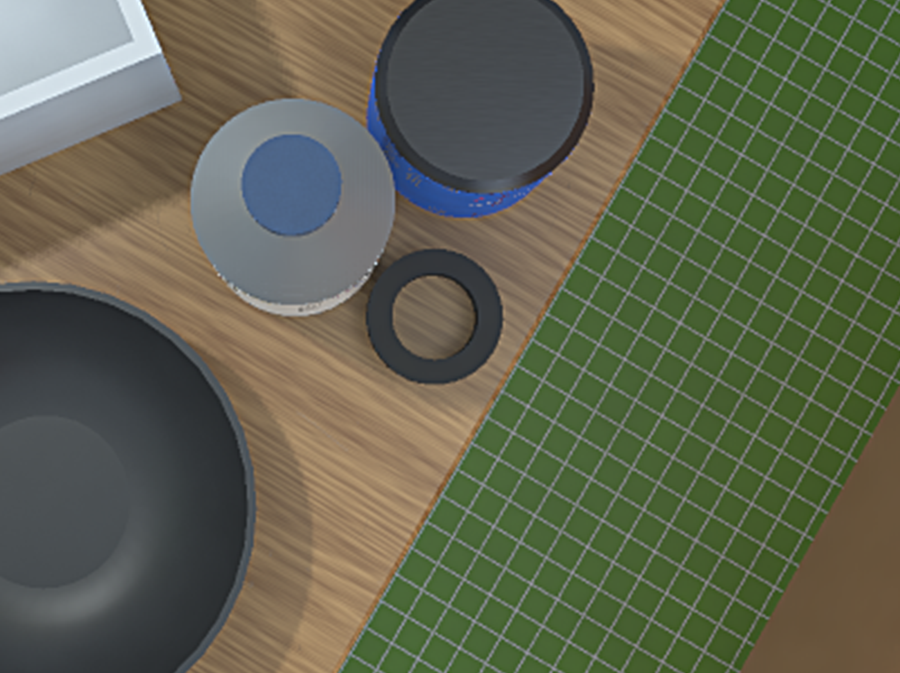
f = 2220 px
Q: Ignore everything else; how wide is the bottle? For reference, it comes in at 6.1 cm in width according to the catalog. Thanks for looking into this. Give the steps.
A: Physical size ≈ 6.1 cm (from the question)
There's nothing to calculate: the width is 6.1 cm.
